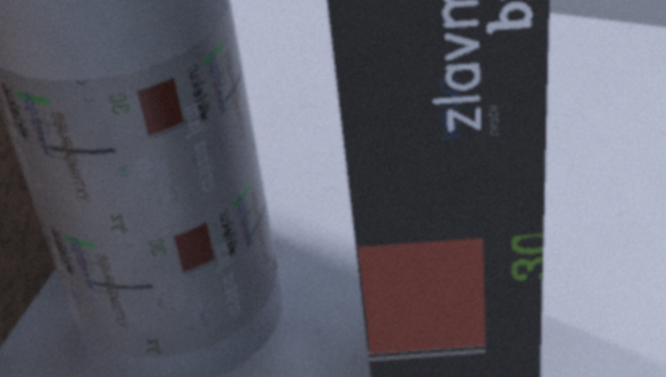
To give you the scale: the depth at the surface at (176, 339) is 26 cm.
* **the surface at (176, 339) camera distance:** 26 cm
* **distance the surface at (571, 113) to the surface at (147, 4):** 16.3 cm
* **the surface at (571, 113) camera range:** 33.4 cm
